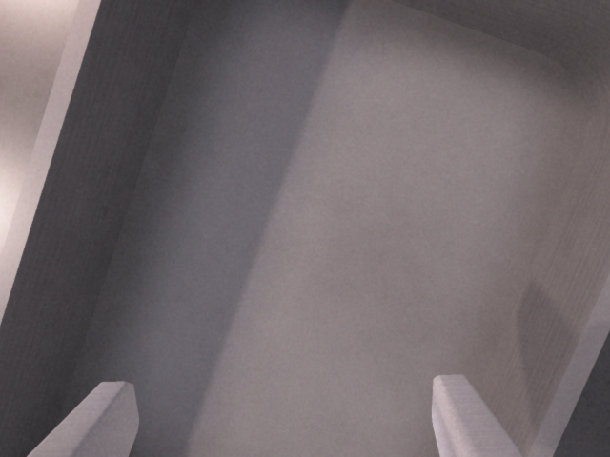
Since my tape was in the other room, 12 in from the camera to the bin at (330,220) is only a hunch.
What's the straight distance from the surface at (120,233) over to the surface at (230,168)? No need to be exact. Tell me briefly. About 2 in.
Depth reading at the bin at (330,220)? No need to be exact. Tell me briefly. Estimated at 9 in.
